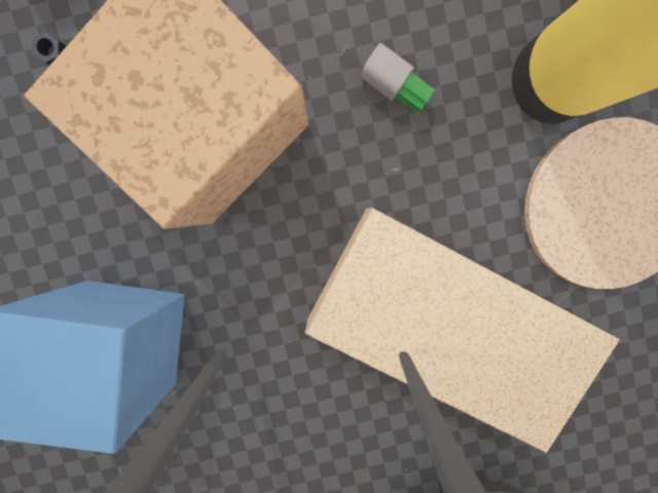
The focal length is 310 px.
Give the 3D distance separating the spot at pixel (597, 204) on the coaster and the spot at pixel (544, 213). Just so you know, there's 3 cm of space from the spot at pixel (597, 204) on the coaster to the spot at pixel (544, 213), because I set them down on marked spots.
From what you told me, 3 cm.
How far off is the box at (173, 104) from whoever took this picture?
12 cm from the camera.
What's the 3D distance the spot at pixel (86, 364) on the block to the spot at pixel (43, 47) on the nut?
16 cm
